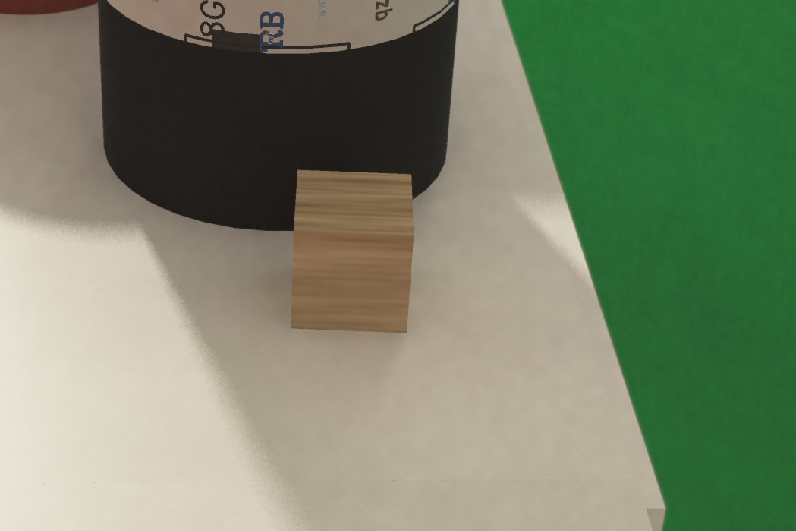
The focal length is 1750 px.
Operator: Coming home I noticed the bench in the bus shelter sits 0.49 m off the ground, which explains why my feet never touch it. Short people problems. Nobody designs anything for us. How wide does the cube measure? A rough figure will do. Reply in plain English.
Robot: Approximately 0.02 m.
